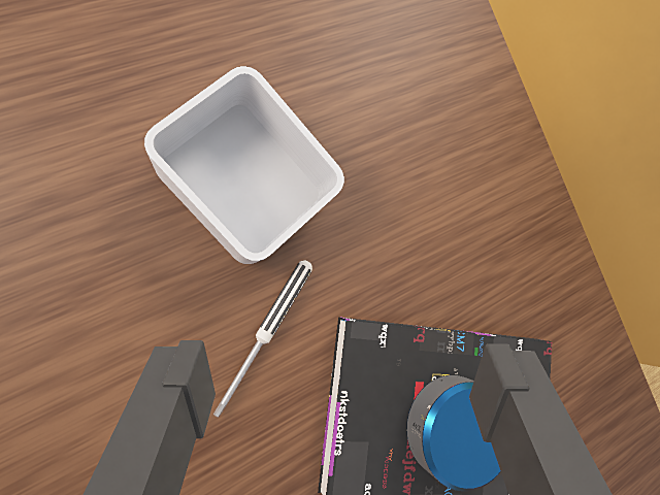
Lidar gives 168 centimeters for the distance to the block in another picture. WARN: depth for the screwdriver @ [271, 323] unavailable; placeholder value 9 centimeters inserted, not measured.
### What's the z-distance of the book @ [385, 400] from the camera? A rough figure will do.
about 34 centimeters

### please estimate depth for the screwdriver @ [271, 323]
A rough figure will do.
about 33 centimeters

